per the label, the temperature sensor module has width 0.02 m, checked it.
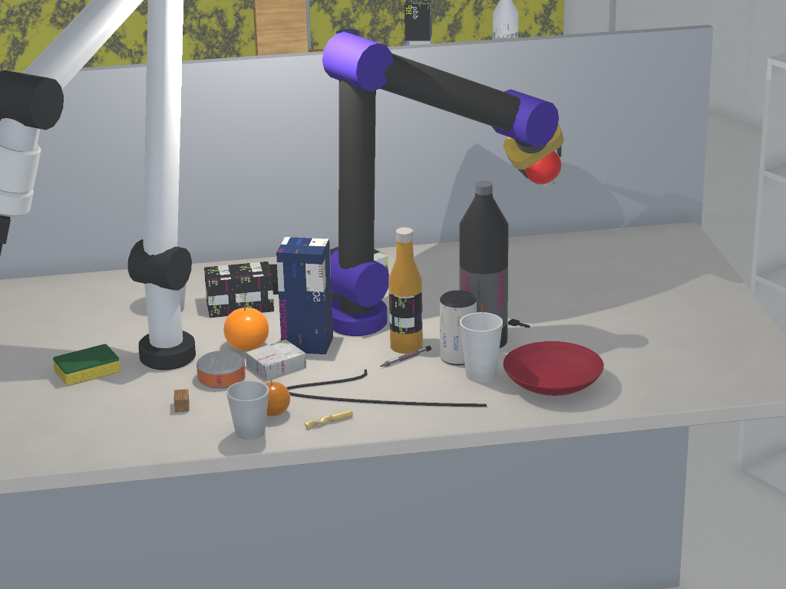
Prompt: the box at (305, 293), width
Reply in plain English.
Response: Something like 0.09 m.

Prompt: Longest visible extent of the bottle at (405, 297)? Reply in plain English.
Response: 0.24 m.

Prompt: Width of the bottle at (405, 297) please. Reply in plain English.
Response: I'd say 0.06 m.

